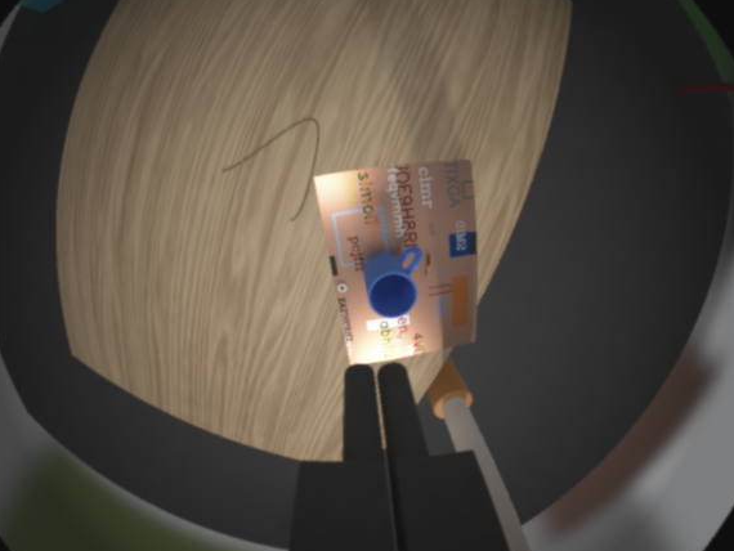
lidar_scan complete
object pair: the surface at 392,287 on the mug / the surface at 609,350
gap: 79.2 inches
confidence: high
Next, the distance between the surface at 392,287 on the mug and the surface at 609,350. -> 79.2 inches
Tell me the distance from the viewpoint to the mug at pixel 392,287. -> approximately 16.6 inches
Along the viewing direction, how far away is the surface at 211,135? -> approximately 12.9 inches
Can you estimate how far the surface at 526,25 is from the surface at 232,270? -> approximately 27 inches
